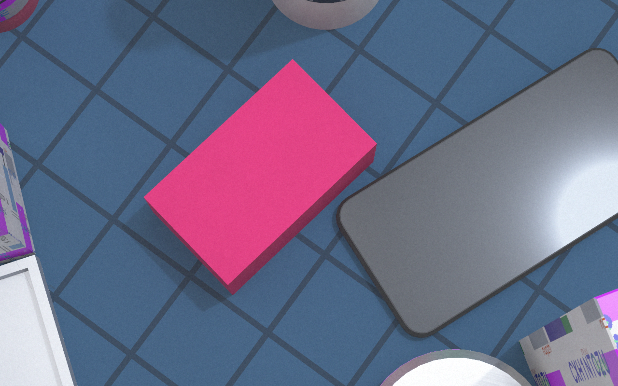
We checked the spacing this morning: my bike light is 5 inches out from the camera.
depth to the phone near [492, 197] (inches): 25.5
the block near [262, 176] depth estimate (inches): 24.3
